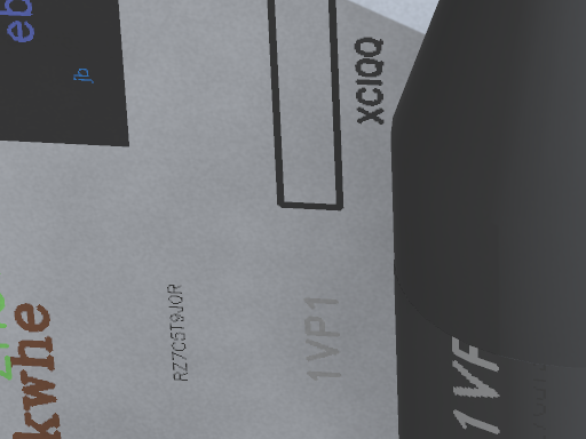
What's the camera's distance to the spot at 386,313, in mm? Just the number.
621
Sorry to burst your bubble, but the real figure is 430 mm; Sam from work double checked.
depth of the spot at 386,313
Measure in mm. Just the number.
430
